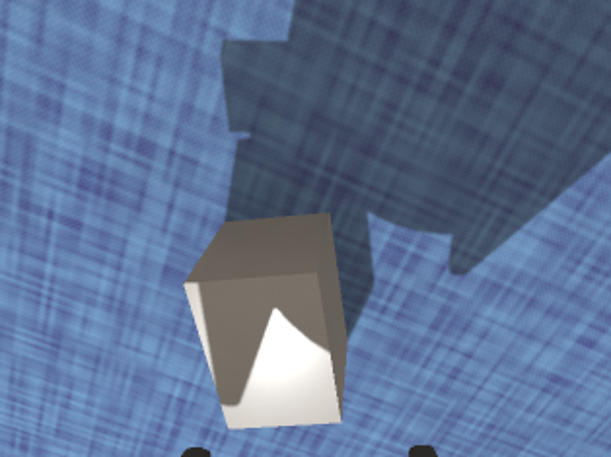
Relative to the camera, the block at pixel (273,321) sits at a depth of 12.3 cm.
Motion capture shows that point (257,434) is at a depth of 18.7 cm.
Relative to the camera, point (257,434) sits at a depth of 18.7 cm.
